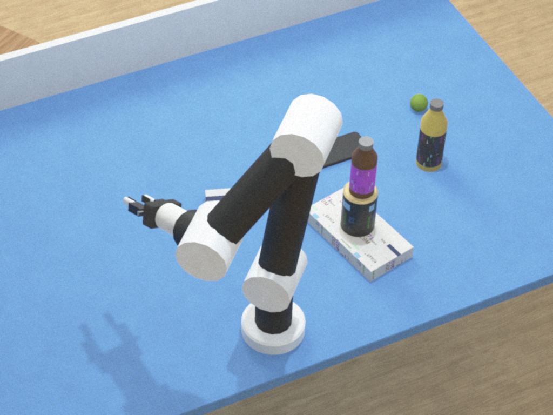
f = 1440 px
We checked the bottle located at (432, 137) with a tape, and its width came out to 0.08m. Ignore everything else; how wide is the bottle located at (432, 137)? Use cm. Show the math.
Real span = 8.0 cm, as given
No estimate is needed, so the answer is 8.0 cm.
